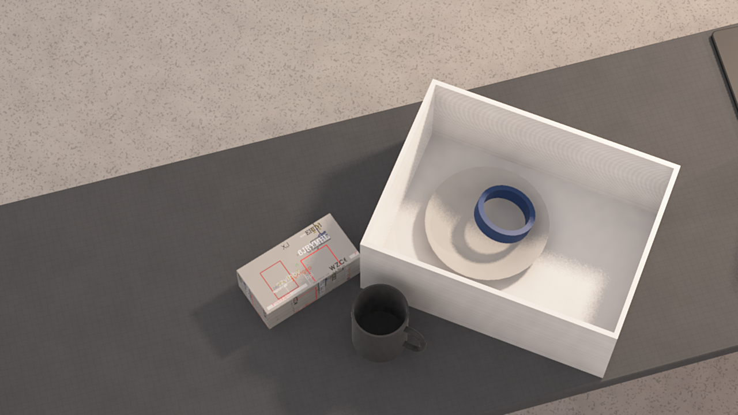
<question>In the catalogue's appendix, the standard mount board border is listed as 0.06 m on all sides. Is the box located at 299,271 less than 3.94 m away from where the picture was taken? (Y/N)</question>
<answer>Y</answer>
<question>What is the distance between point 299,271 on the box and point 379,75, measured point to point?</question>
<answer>1.06 m</answer>
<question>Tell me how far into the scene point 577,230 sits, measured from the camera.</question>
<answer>2.78 m</answer>
